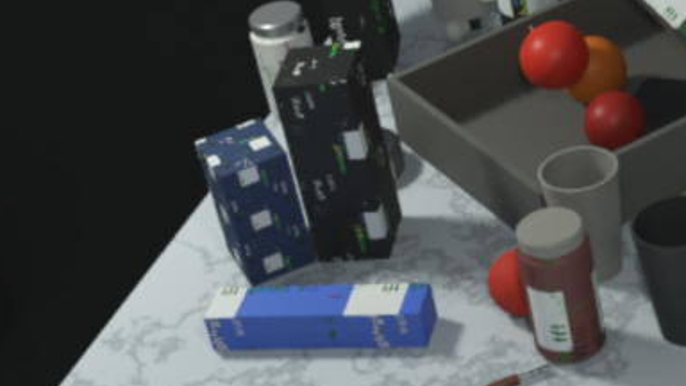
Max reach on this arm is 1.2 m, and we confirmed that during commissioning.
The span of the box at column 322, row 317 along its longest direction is 0.2 m.
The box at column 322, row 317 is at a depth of 1.7 m.
